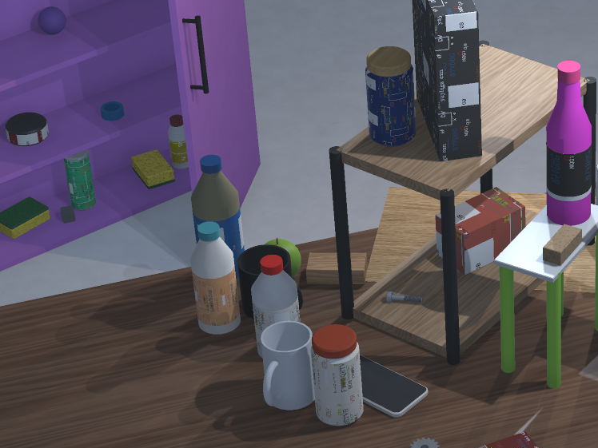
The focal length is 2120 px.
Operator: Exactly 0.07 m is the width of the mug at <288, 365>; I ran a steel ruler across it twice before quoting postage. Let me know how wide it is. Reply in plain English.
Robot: That's given as 0.07 m.
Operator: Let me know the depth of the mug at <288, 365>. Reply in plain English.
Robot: 2.99 m.
